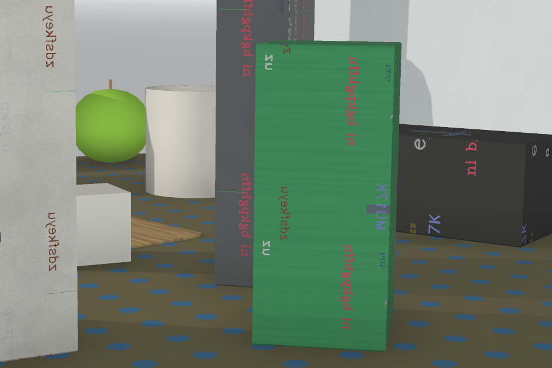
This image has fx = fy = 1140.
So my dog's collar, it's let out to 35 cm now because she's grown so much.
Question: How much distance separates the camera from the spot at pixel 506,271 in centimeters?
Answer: 71

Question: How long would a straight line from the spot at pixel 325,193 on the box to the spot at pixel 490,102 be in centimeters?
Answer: 50

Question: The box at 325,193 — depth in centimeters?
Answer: 52

